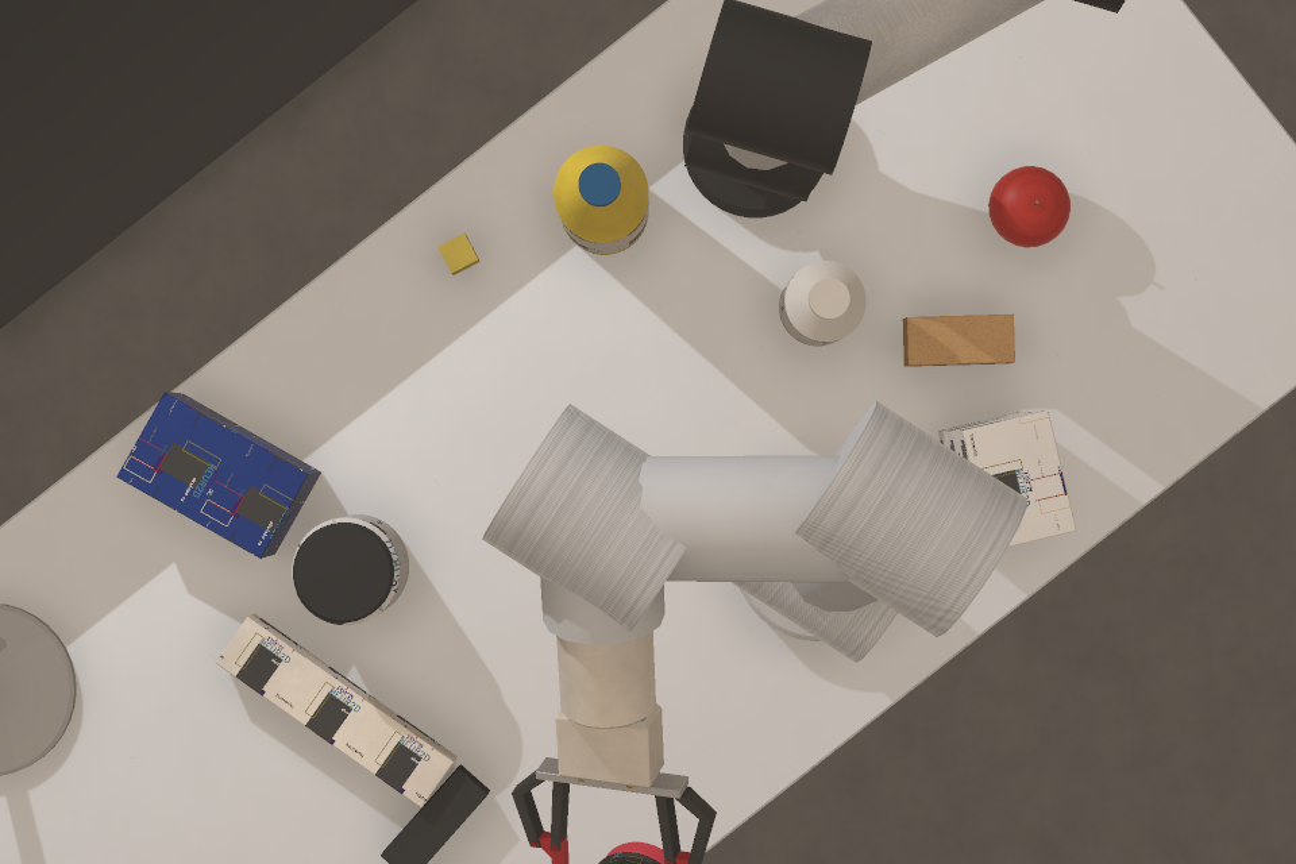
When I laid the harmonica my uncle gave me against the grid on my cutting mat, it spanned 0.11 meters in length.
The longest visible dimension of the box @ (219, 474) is 0.13 meters.
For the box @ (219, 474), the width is 0.08 meters.
